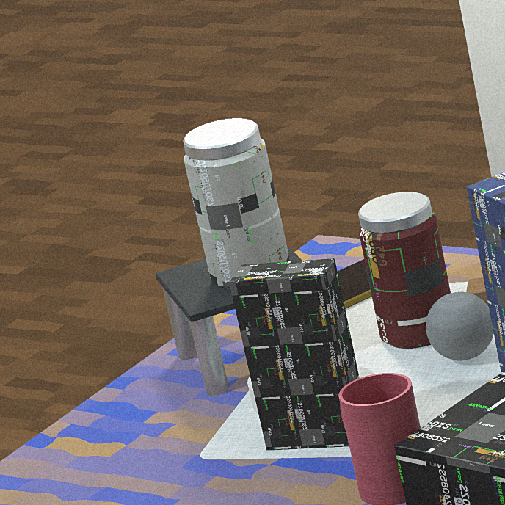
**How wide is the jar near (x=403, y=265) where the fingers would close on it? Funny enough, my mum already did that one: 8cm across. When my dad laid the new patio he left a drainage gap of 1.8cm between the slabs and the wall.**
8cm

